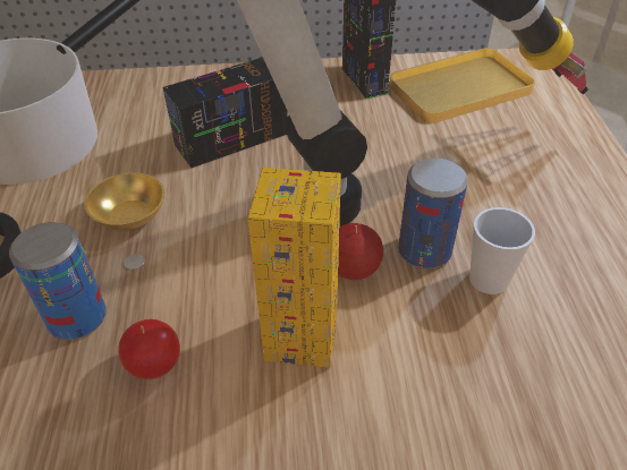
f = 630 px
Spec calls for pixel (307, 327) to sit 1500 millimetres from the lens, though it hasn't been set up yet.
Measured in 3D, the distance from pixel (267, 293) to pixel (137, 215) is 313 millimetres.
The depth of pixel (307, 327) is 613 millimetres.
